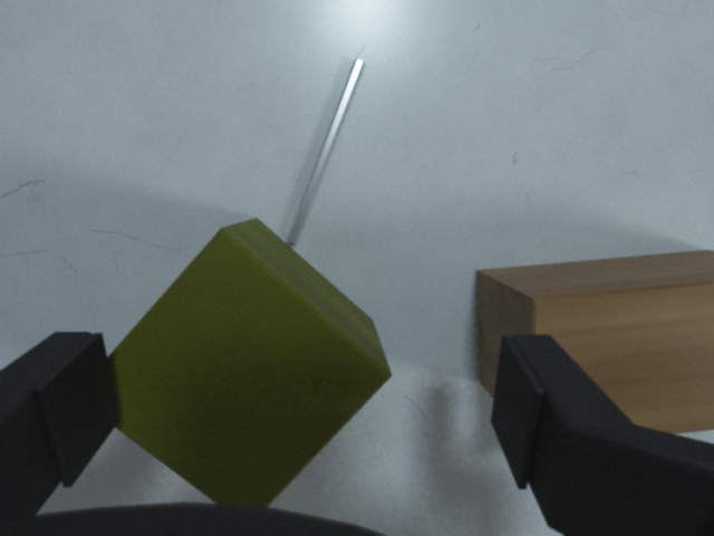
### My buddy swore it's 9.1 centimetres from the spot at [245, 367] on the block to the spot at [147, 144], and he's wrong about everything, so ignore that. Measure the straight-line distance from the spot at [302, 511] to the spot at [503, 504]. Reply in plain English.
Around 6.8 centimetres.

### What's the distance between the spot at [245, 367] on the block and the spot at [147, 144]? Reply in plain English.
My estimate is 7.7 centimetres.

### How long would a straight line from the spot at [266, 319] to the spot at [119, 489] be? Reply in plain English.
10 centimetres or so.

